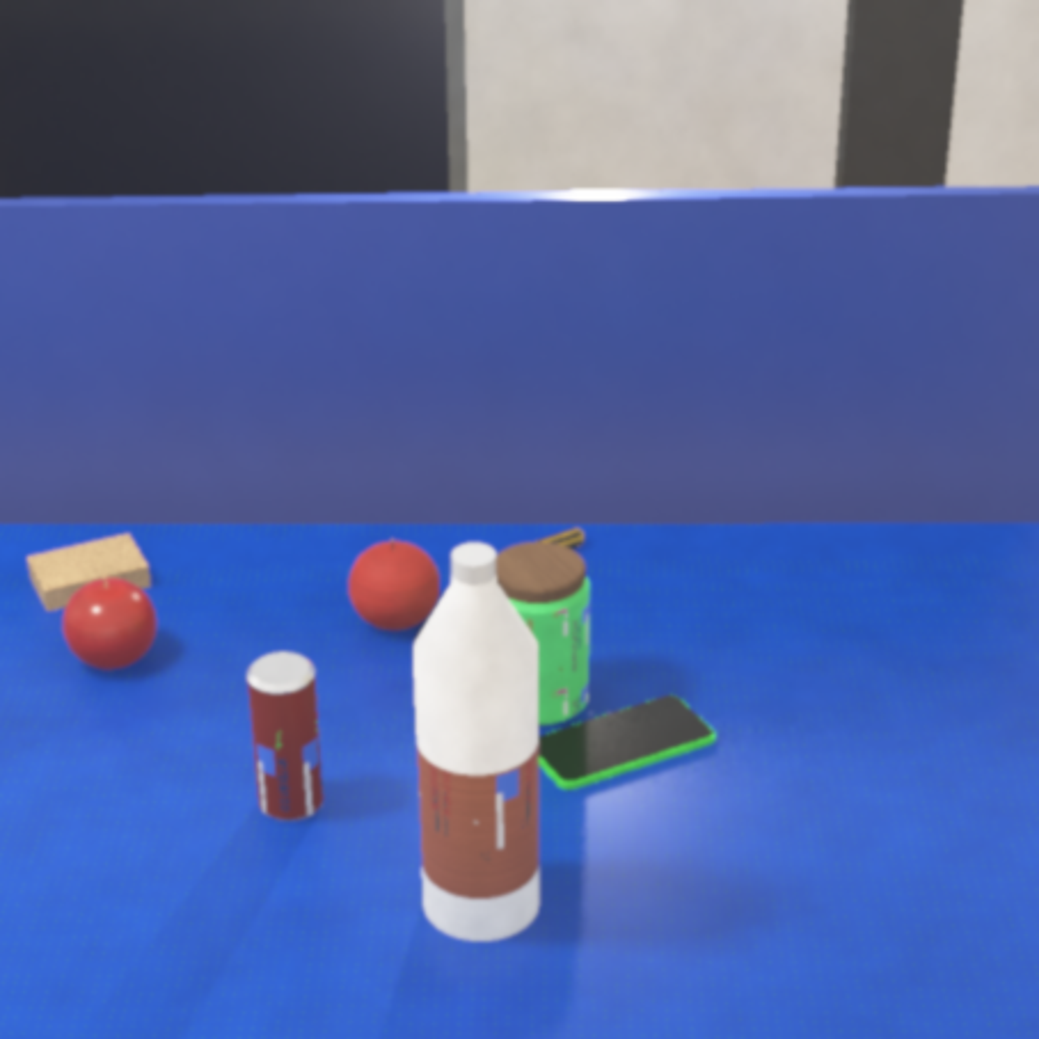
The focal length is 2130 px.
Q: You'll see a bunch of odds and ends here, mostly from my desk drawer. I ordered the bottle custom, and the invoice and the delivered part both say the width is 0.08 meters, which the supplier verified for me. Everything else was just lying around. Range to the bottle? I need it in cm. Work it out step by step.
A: Actual span = 8.0 cm, as given
Opposite edges: (417, 741), (536, 741)
Apparent span = 536 - 417 = 119 px
Depth = focal length · actual span / apparent span = 2130 · 8.0 / 119 = 143.2 cm
